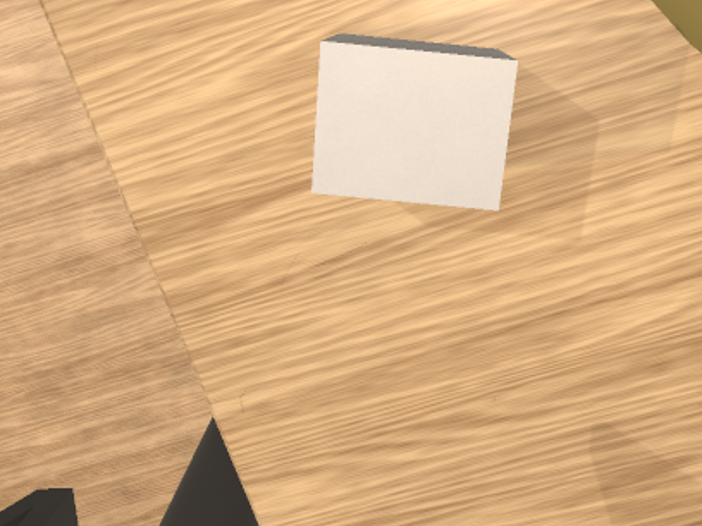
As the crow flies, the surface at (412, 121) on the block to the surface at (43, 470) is 113 centimeters.
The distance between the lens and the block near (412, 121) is 22 centimeters.
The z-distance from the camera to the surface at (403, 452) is 31 centimeters.
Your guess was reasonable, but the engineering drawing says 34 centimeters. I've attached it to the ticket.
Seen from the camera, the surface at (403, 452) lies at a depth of 34 centimeters.
